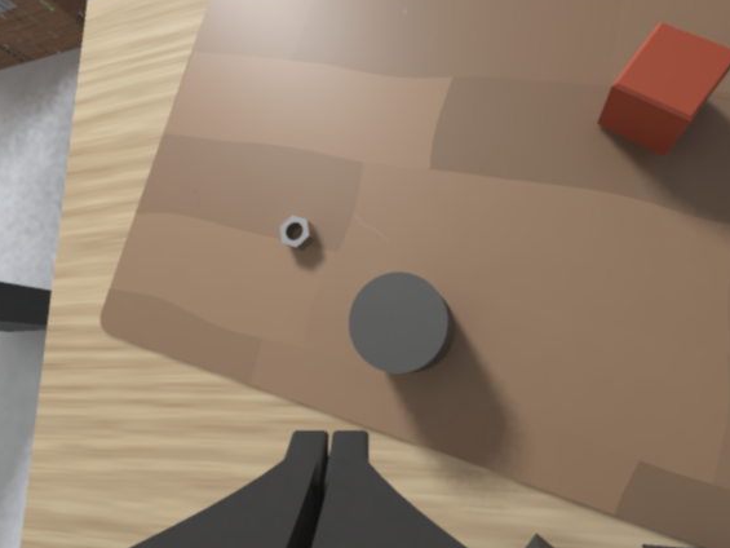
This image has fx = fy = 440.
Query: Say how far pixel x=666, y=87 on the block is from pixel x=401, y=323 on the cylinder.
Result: 141 millimeters
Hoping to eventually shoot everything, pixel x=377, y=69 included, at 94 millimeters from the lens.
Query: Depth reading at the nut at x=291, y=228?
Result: 245 millimeters
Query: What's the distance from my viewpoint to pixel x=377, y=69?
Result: 255 millimeters
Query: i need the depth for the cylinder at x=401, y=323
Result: 188 millimeters
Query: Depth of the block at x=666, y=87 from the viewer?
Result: 177 millimeters
